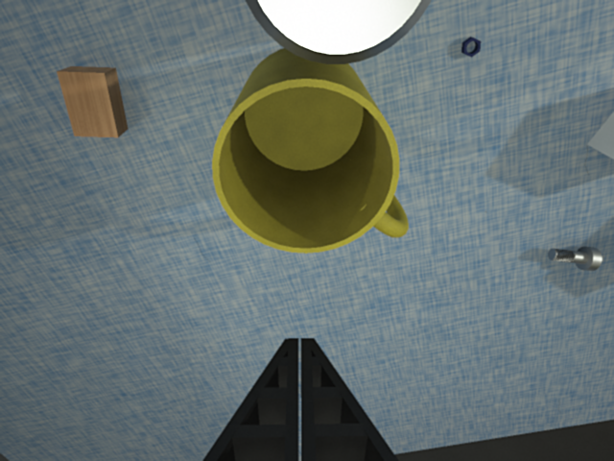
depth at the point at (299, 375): 40 centimetres
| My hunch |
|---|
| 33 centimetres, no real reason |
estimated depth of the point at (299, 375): 40 centimetres
